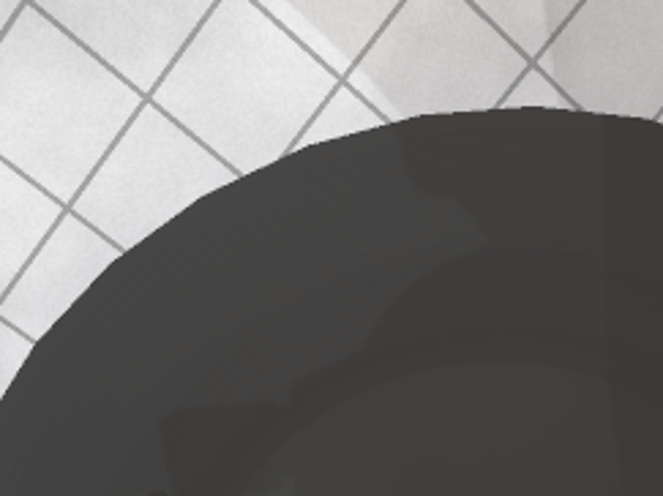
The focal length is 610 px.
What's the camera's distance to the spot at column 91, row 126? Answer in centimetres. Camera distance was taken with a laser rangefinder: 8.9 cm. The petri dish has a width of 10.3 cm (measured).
8.9 cm
